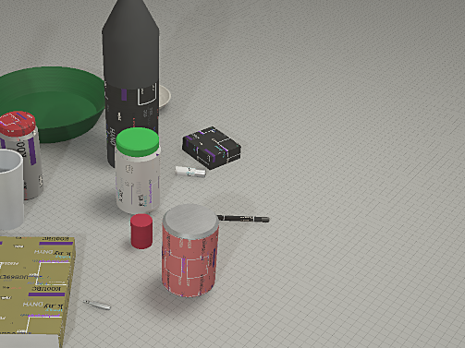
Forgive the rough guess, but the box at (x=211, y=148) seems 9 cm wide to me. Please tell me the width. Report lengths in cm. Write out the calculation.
Distance from the camera ≈ 126.3 cm
Edges: (190, 134), (230, 161)
Apparent size = √((230 - 190)² + (161 - 134)²) = 48 px
Focal length ≈ 730 px
Actual size = distance from the camera · apparent size / focal length = 126.3 · 48 / 730 = 8.3 cm
